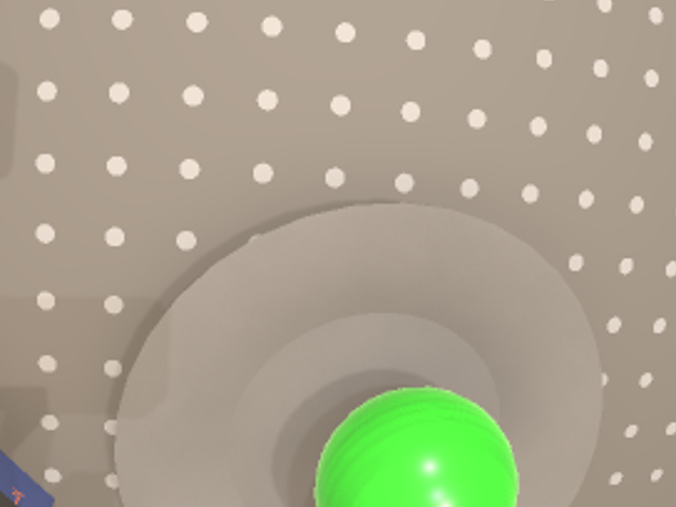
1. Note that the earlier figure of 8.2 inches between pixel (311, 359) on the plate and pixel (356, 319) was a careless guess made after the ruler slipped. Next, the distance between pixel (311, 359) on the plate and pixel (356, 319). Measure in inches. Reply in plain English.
Just about 0.8 inches.
